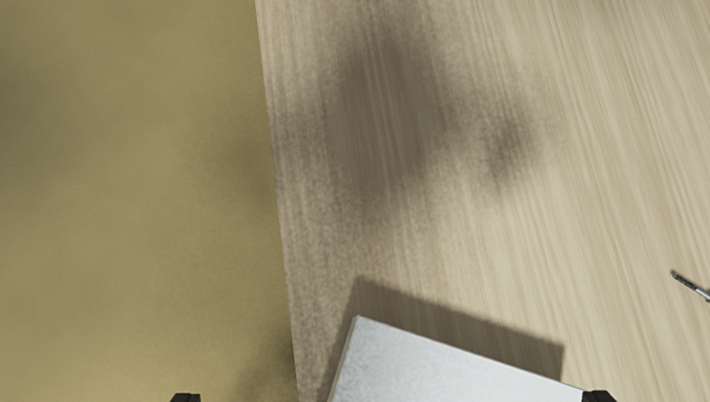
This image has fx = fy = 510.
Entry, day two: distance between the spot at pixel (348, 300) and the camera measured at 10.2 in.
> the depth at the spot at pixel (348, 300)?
It's 10.2 in, as stated.
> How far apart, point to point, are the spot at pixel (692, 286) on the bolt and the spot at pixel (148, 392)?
Straight line: 11.2 in.
